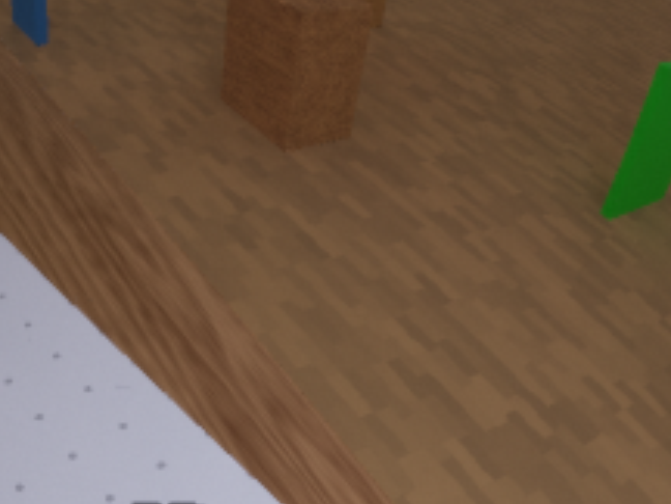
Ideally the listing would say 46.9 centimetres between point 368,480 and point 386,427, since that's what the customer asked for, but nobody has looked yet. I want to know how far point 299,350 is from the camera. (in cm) 139.6 cm
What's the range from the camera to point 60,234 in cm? 52.5 cm
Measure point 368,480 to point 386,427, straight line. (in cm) 90.1 cm
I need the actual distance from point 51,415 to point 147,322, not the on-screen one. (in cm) 9.5 cm
